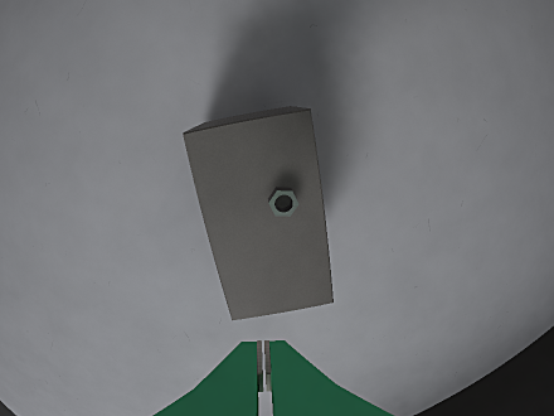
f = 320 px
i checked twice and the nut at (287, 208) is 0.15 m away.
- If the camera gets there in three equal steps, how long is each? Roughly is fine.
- 0.05 m
